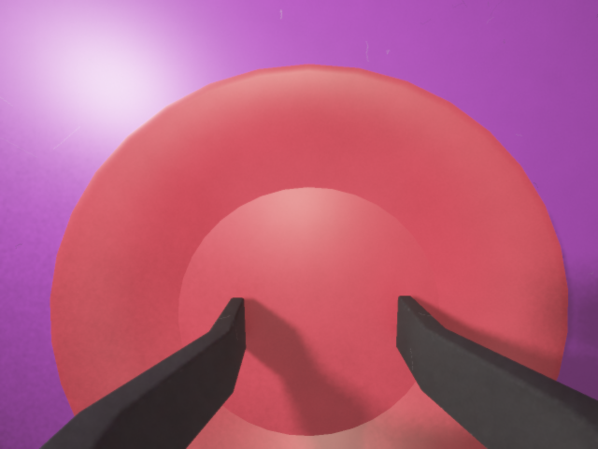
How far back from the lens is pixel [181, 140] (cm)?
about 12.8 centimeters
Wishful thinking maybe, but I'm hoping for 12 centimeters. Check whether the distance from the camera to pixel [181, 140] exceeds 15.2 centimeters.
no
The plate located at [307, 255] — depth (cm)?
about 14.9 centimeters
